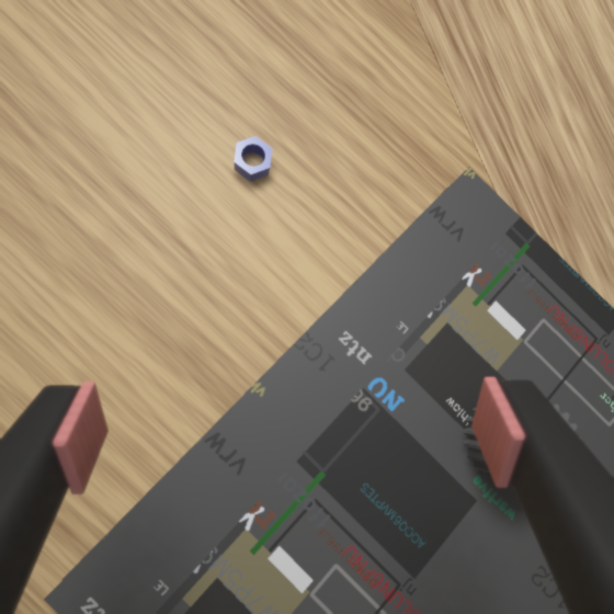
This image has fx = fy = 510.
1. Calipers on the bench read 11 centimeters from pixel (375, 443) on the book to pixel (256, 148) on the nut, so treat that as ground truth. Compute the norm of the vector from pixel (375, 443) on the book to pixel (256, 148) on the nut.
11 centimeters
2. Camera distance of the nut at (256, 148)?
18 centimeters
